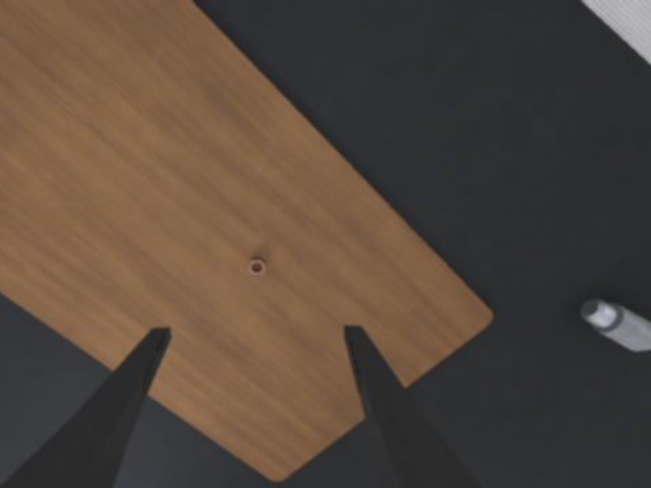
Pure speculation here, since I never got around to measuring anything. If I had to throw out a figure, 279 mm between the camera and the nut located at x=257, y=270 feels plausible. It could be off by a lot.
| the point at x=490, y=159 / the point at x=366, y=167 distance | 69 mm |
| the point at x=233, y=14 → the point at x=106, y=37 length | 65 mm |
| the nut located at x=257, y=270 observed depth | 249 mm |
